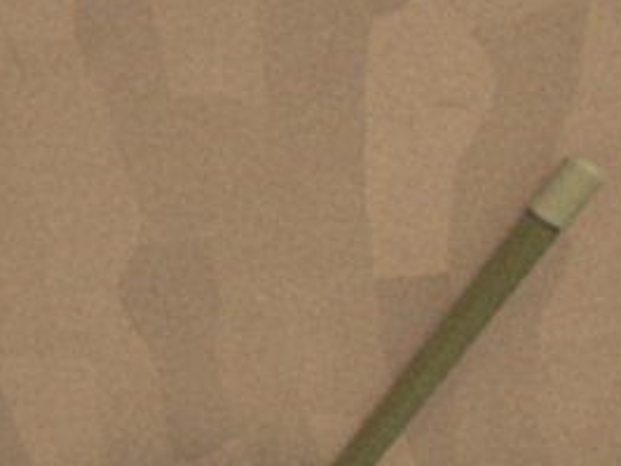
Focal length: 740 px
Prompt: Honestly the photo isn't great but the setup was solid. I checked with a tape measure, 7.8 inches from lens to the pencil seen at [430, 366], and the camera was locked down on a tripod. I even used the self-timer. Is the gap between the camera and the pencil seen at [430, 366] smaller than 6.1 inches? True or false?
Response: False

